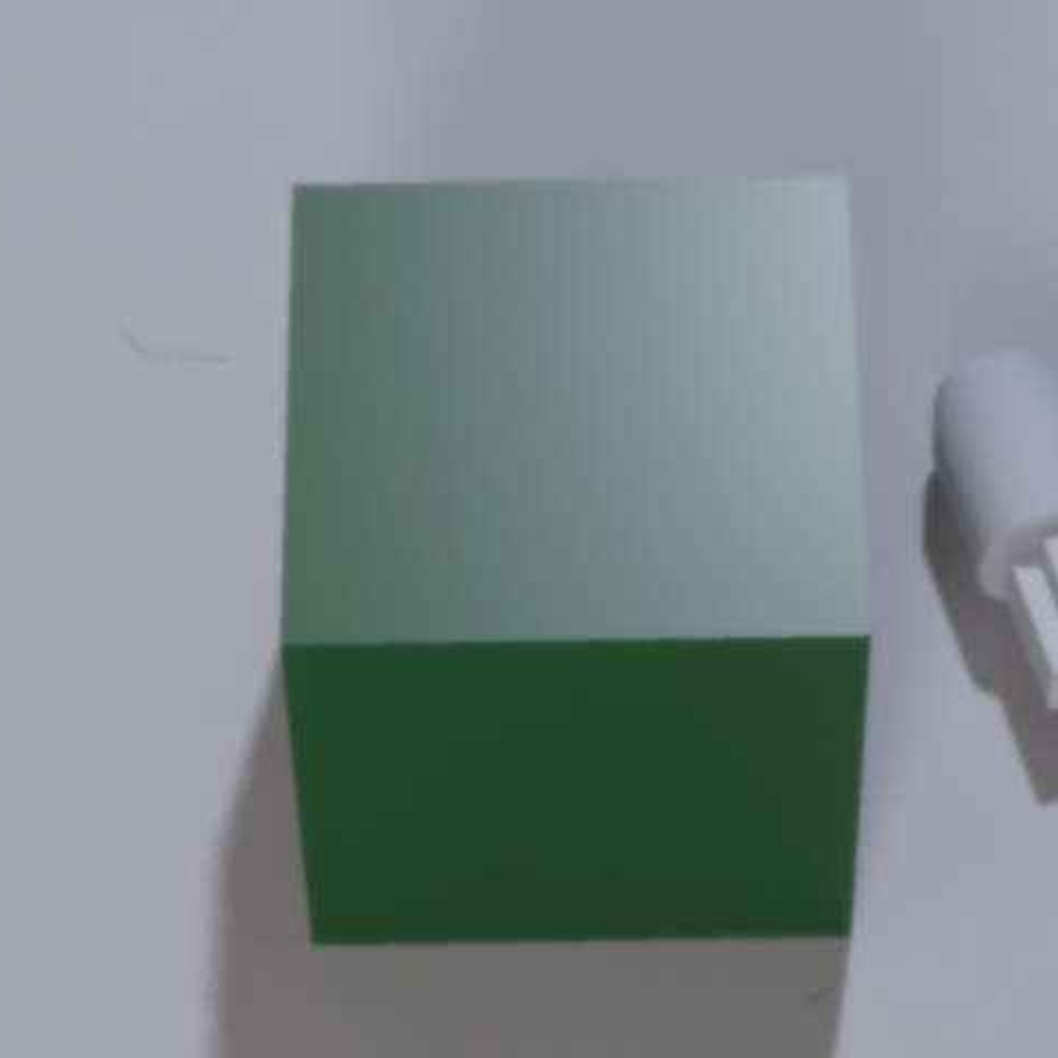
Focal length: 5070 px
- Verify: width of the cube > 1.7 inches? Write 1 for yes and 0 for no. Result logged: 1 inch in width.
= 0
